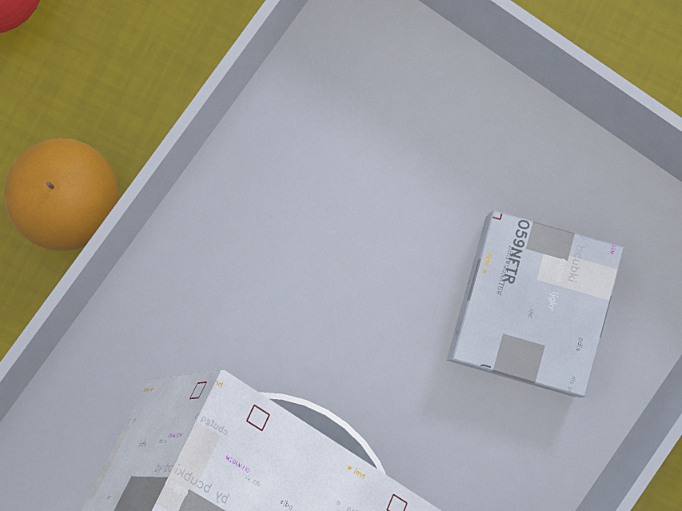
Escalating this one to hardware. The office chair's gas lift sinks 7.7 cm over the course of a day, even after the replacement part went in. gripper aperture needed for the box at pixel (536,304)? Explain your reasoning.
Depth ≈ 70.3 cm
Edges: (467, 285), (604, 322)
Apparent size = √((604 − 467)² + (322 − 285)²) = 142 px
Focal length ≈ 1300 px
Physical size = depth × apparent size ÷ focal length = 70.3 × 142 ÷ 1300 = 7.7 cm
